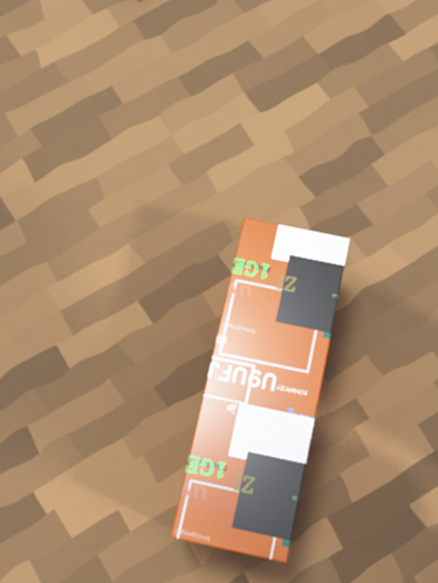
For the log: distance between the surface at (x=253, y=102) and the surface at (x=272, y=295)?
20.6 centimeters
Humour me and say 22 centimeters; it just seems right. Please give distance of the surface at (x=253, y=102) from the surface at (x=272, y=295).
20.6 centimeters
